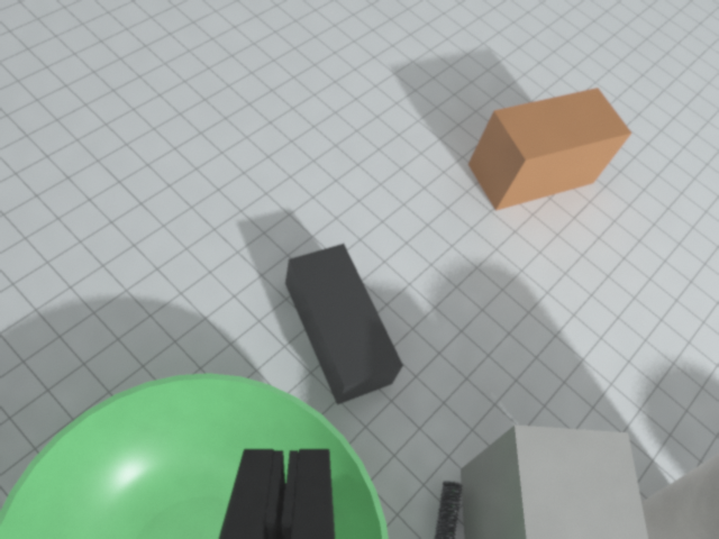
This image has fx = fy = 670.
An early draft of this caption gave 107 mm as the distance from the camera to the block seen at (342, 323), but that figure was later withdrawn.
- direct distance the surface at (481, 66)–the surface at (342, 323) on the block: 298 mm.
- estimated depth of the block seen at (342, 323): 395 mm.
